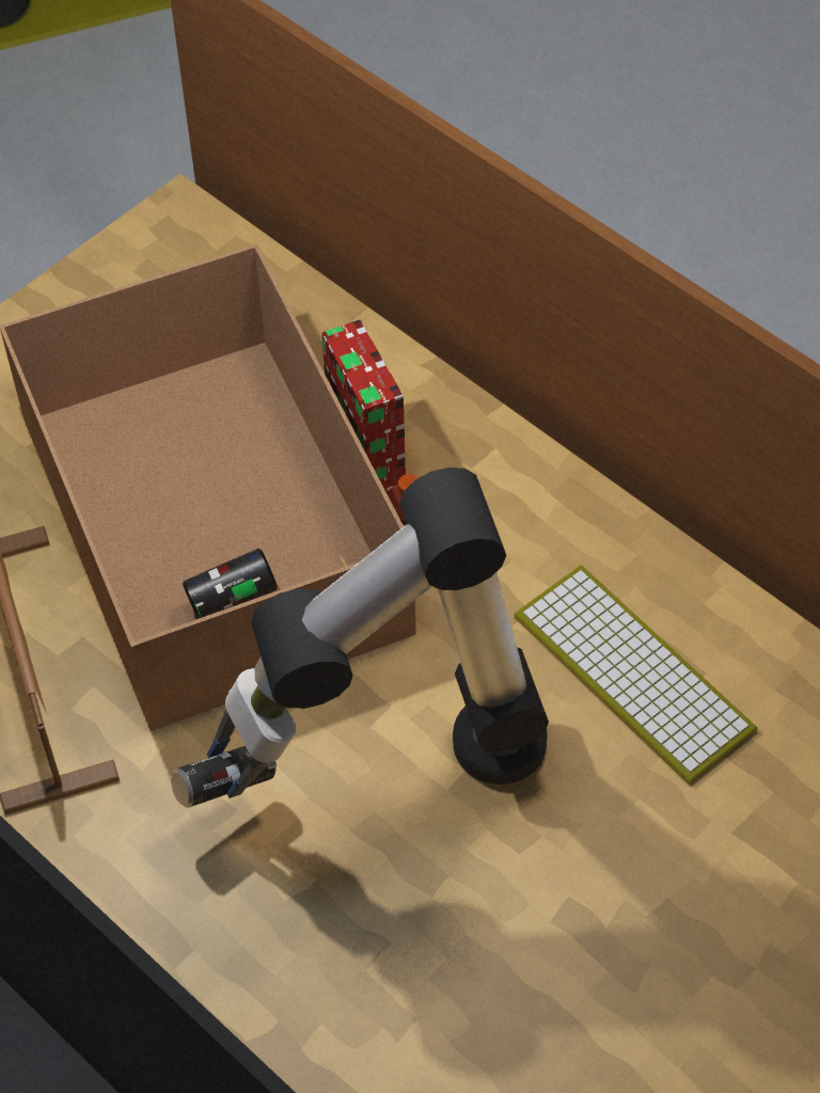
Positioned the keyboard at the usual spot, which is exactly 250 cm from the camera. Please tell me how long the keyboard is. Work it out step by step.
Depth = 250.0 cm (your figure)
Endpoints: (547, 588), (723, 756)
Span in the image = sqrt((723 - 547)**2 + (756 - 588)**2) = 243 px
Focal length ~ 2130 px
True span = depth * span in the image / focal length = 250.0 * 243 / 2130 = 28.5 cm
